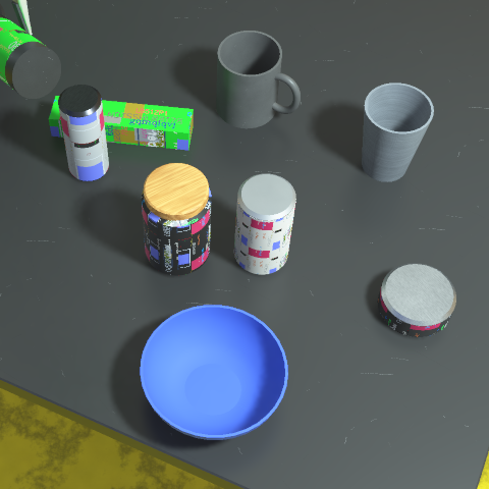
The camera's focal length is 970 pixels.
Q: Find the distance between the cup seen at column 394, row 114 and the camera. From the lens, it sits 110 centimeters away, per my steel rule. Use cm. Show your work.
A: Depth ≈ 110.0 cm (your figure)
There's nothing to calculate: the depth is 110.0 cm.
